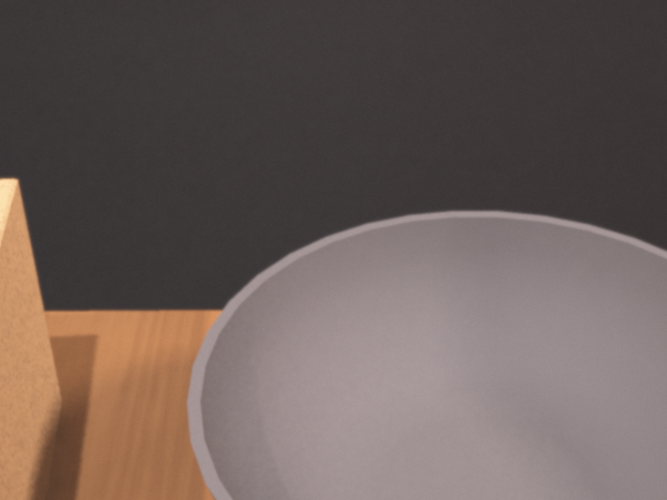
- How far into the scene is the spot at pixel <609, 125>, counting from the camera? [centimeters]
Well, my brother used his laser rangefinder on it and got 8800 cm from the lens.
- That 8800 cm doesn't fit this picture. I'd estimate 61.4 cm.
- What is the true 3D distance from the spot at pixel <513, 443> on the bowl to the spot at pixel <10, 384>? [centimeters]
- about 13 cm
